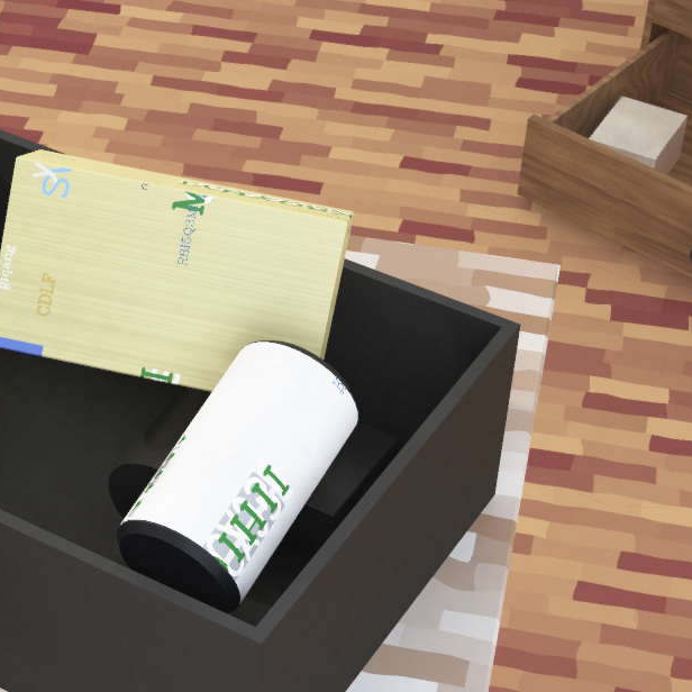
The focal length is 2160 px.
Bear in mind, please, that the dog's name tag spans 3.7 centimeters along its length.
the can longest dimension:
12.9 centimeters
